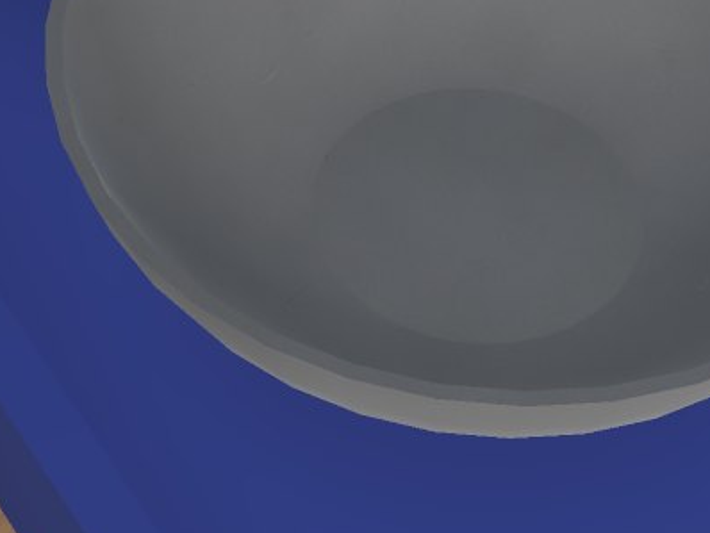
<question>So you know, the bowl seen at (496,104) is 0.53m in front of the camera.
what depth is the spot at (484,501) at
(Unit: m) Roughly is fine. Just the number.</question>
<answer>0.51</answer>
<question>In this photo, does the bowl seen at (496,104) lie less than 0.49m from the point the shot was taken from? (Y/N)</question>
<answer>N</answer>
